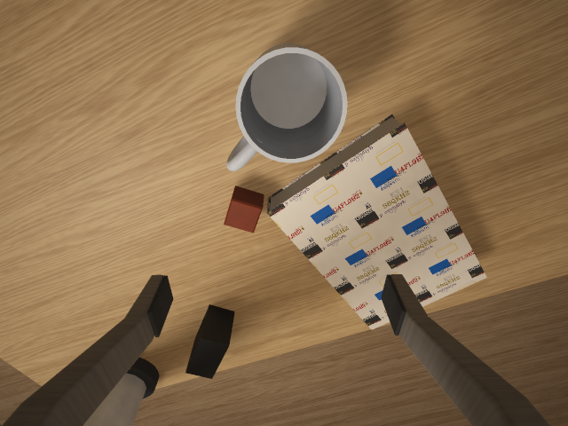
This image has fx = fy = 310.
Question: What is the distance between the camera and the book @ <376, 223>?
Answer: 11.8 in

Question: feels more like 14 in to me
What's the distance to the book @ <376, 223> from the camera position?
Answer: 11.8 in

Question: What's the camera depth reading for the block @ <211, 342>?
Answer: 14 in

